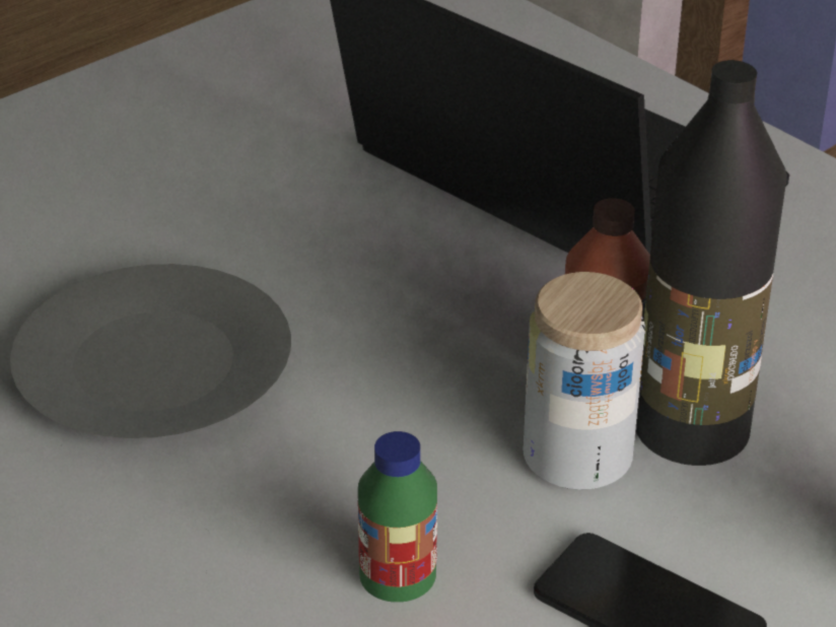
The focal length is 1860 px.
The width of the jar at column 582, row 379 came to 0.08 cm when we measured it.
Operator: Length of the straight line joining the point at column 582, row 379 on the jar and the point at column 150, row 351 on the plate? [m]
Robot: About 0.37 m.
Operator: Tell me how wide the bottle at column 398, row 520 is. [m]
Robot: About 0.05 m.
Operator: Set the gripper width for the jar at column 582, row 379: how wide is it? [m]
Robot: Roughly 0.08 m. The 0.08 cm figure must have the wrong number or unit.
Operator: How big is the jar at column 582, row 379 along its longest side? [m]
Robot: About 0.16 m.
